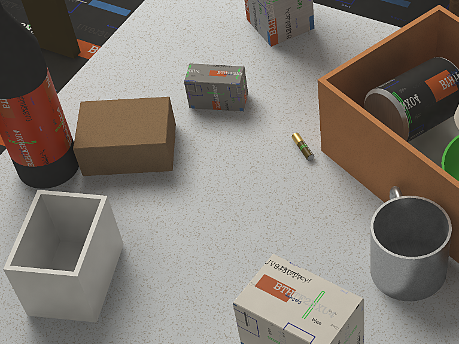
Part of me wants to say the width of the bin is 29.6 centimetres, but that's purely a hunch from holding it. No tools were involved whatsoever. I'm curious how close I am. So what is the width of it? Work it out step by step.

Depth ~ 101.4 cm
Endpoints: (17, 238), (113, 271)
Size in the image = sqrt((113 - 17)**2 + (271 - 238)**2) = 102 px
Focal length ~ 940 px
Real size = depth * size in the image / focal length = 101.4 * 102 / 940 = 11.0 cm
